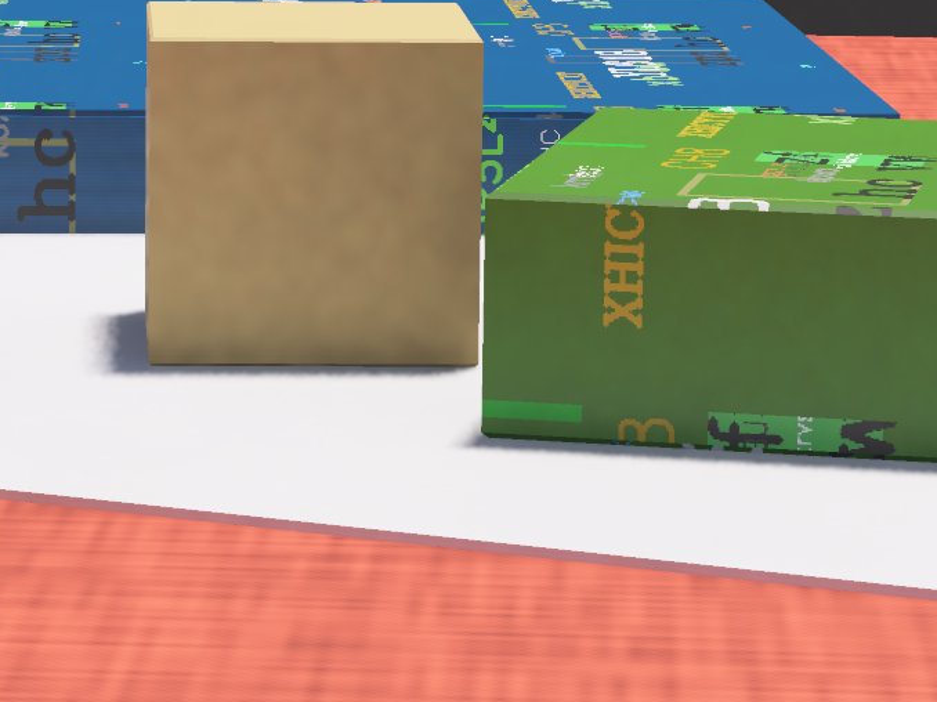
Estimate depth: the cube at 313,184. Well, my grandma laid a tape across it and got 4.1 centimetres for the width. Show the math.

True size ≈ 4.1 cm (as stated)
Edge pixels: (145, 183), (480, 183)
Apparent size = 480 − 145 = 335 px
Focal length ≈ 4850 px
Depth = focal length × true size ÷ apparent size = 4850 × 4.1 ÷ 335 = 59.4 cm
